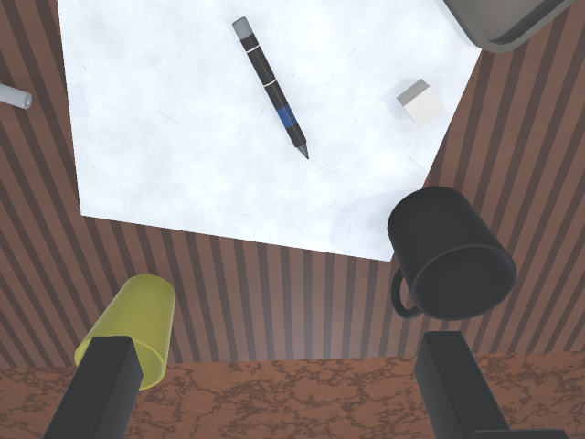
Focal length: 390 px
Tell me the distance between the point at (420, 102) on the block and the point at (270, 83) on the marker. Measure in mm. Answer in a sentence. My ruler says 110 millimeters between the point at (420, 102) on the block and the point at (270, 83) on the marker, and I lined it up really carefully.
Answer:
You said it's 110 millimeters.
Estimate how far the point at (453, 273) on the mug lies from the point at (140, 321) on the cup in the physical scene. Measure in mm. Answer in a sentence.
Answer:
It comes to 282 millimeters.
